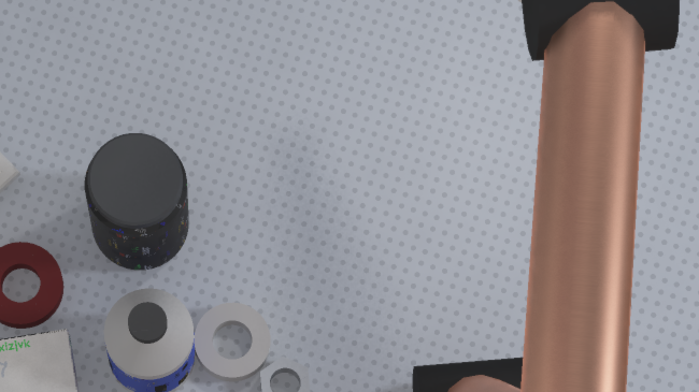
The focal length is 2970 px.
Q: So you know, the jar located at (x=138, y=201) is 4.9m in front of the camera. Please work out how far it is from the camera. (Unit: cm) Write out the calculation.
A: Distance: about 490.0 cm (from the question)
No estimate is needed, so the answer is 490.0 cm.
